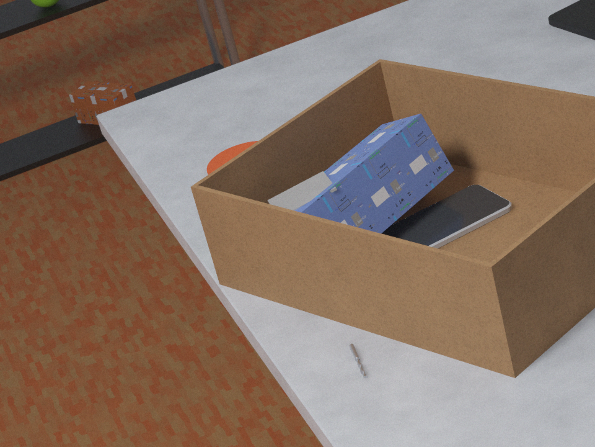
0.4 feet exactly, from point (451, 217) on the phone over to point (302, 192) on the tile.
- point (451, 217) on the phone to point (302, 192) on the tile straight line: 0.4 feet
